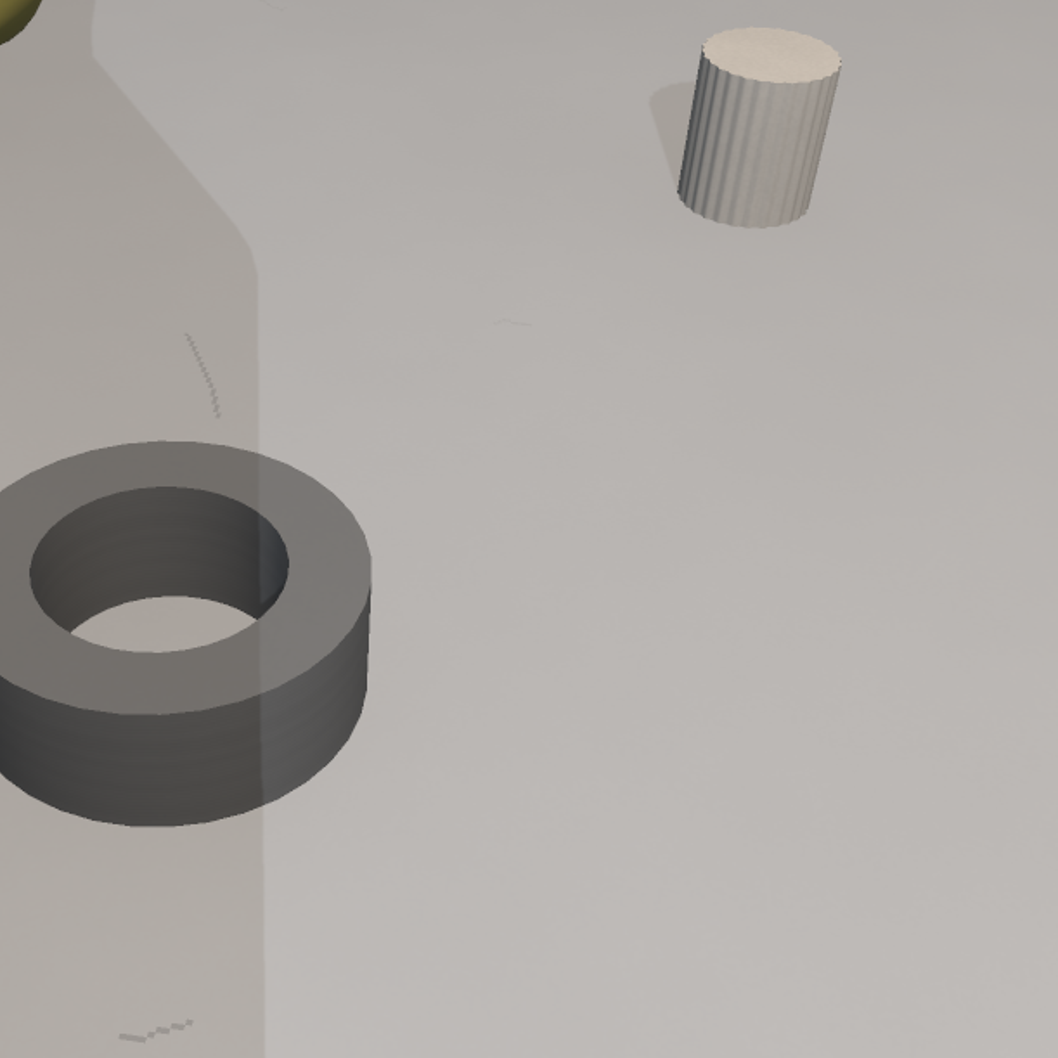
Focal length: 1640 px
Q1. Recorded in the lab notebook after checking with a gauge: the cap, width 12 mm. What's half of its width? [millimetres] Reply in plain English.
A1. That would be 6 millimetres.

